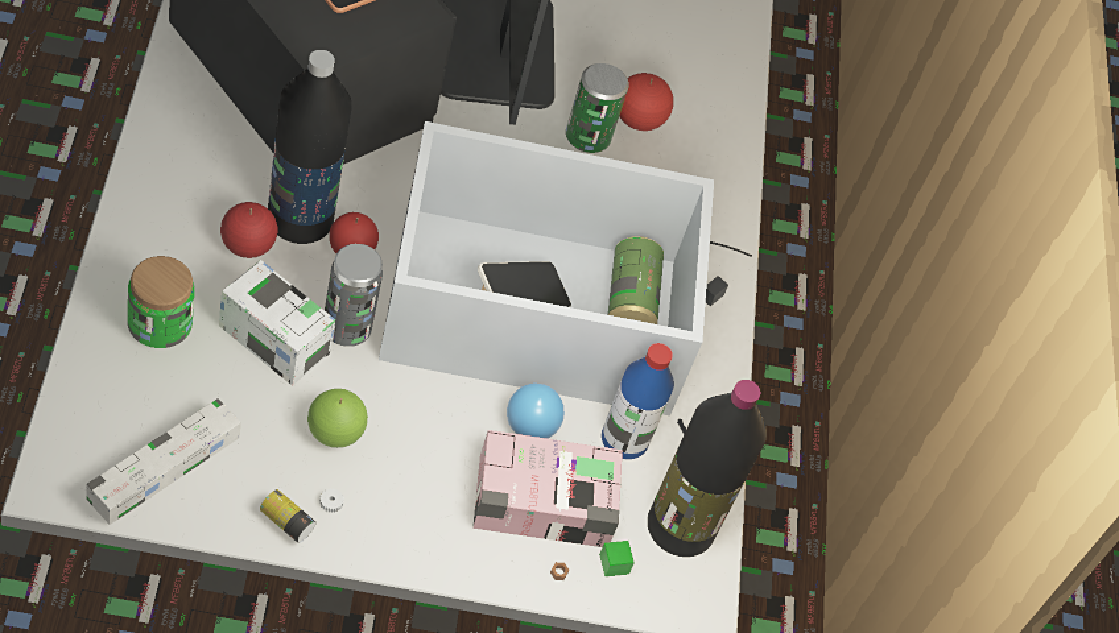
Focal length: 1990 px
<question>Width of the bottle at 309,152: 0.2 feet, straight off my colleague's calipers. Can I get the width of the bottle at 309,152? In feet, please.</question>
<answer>0.2 feet</answer>
